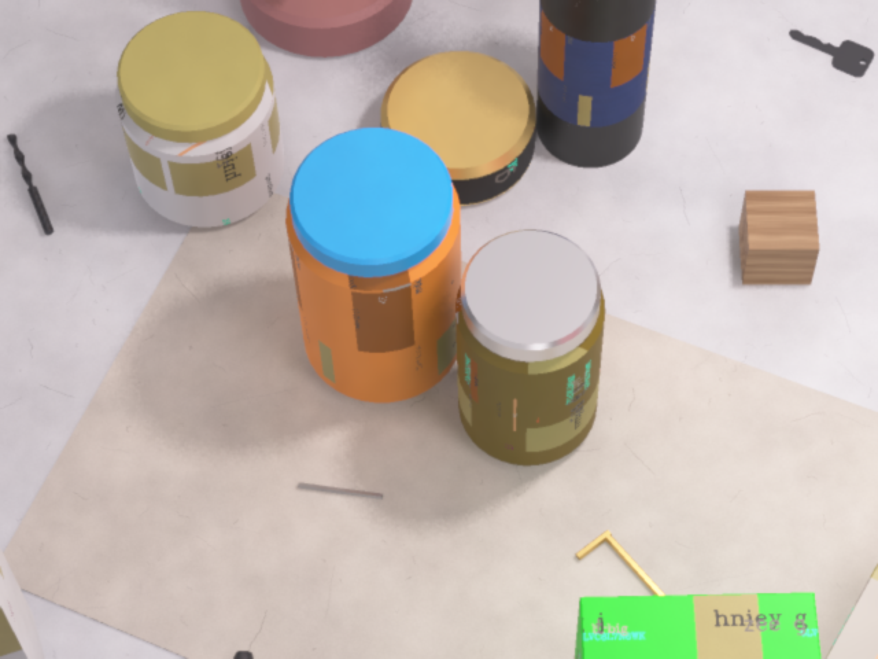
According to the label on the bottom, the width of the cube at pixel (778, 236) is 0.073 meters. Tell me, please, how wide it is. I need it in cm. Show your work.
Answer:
Actual size ≈ 7.3 cm, as given
No estimate is needed, so the answer is 7.3 cm.
